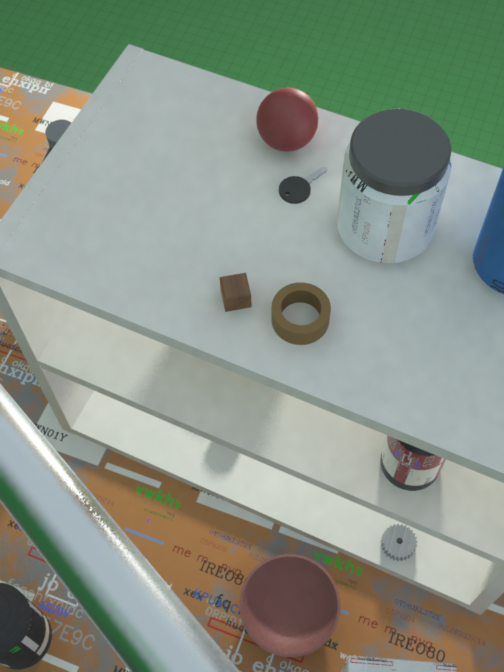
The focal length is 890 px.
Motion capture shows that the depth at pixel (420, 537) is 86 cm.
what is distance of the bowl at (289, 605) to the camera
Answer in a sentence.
That's 84.2 cm.
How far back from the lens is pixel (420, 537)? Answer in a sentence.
The answer is 86 cm.
